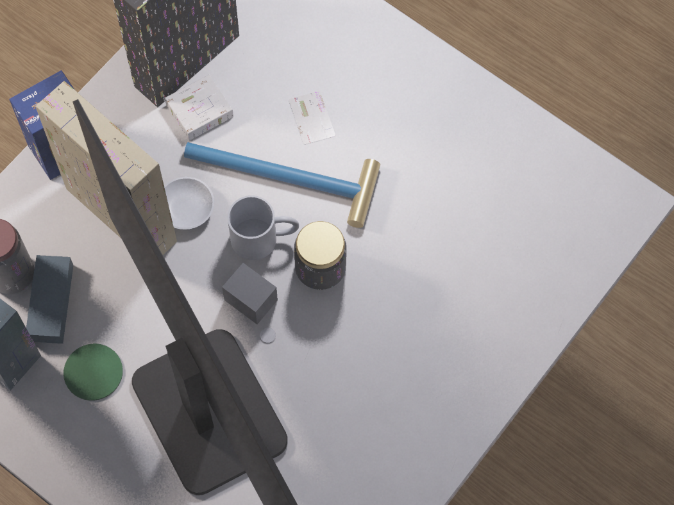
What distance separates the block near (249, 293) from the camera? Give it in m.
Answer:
2.34
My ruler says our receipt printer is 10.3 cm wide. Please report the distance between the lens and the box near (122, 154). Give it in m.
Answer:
2.17
